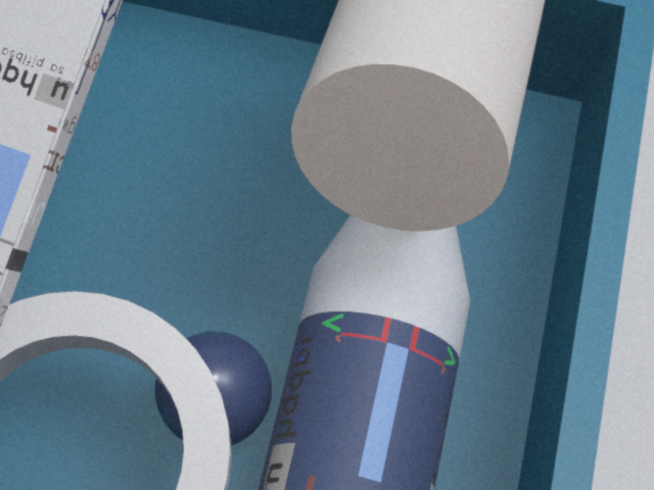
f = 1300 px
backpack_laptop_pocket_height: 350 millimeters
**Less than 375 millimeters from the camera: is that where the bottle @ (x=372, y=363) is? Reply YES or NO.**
NO

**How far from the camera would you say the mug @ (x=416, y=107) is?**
Looks like 382 millimeters.

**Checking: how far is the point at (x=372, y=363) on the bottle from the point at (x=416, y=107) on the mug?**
102 millimeters or so.

